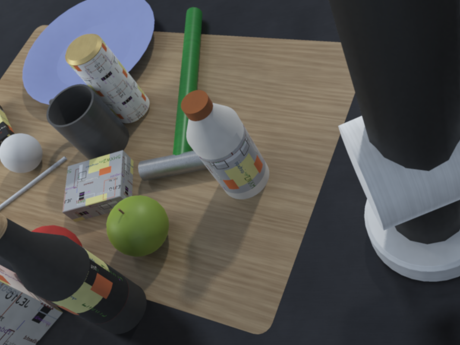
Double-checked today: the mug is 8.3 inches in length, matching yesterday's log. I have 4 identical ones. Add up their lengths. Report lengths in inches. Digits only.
33.2

